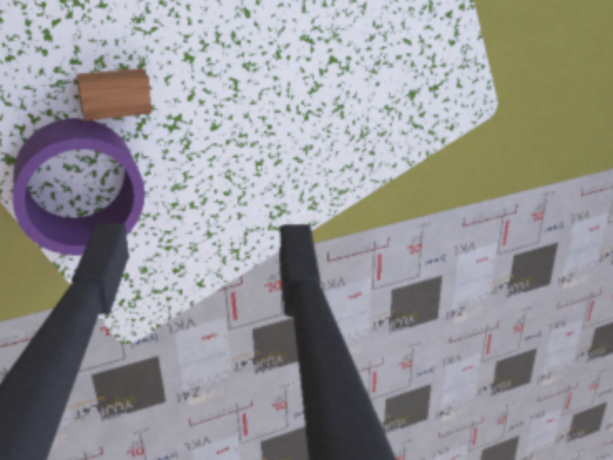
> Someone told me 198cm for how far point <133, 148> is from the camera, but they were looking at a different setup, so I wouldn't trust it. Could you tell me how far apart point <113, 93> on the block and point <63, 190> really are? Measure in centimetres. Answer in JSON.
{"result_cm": 10}
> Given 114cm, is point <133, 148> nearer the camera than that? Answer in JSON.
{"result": true}
